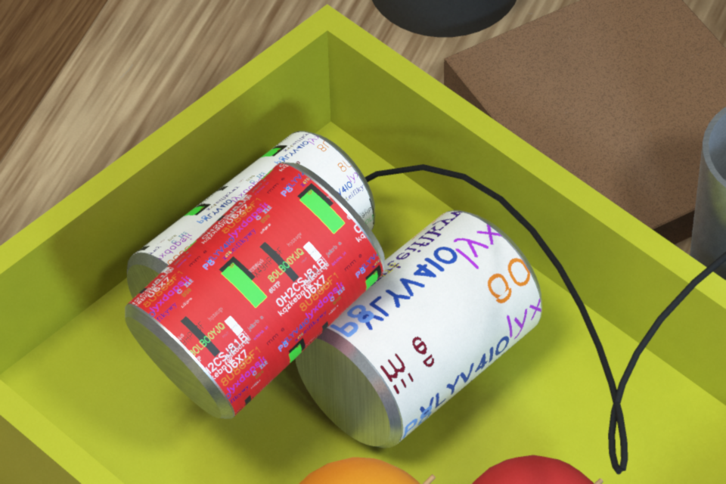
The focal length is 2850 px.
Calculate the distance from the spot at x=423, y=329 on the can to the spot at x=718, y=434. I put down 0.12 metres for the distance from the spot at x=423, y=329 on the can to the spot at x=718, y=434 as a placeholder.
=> 0.16 metres.
